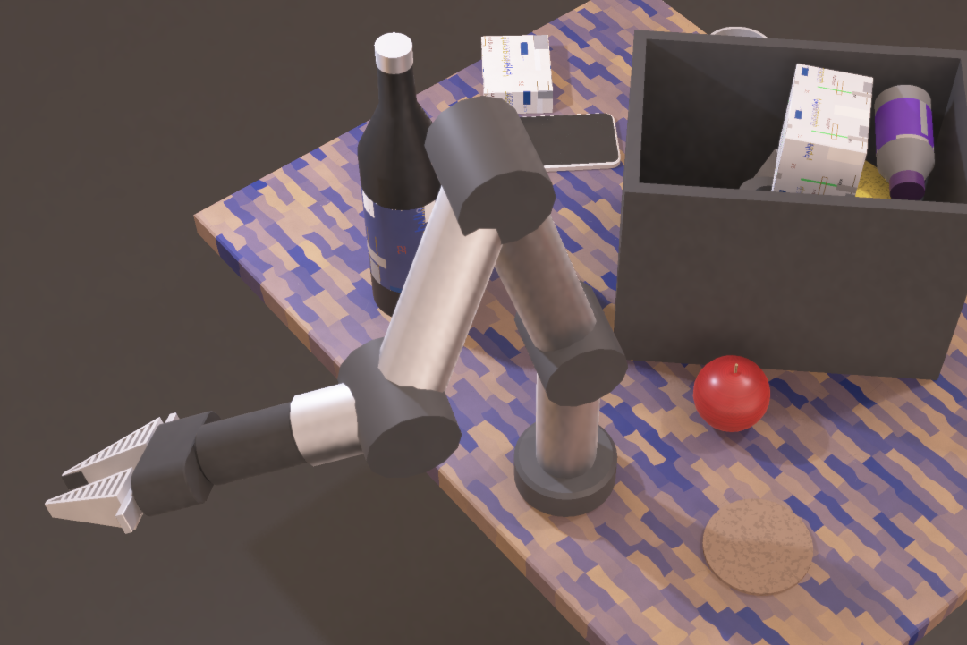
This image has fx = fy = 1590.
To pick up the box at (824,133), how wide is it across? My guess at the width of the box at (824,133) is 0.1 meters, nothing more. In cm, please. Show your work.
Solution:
Depth ≈ 132.3 cm
Edges: (783, 127), (866, 142)
Apparent size = sqrt((866 - 783)^2 + (142 - 127)^2) = 84 px
Real size = depth * apparent size / focal length = 132.3 * 84 / 1590 = 7.0 cm
